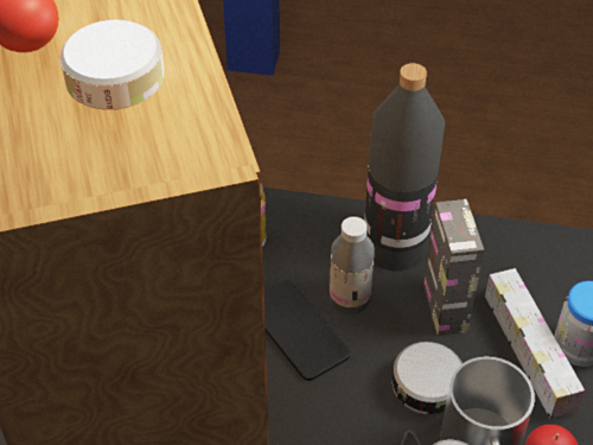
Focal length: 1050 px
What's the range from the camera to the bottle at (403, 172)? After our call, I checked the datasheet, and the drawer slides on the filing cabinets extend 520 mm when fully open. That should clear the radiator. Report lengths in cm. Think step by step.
Real size ≈ 8.4 cm
Opposite edges: (369, 165), (438, 170)
Apparent size = √((438 − 369)² + (170 − 165)²) = 69 px
Distance = focal length × real size / apparent size = 1050 × 8.4 / 69 = 127.8 cm
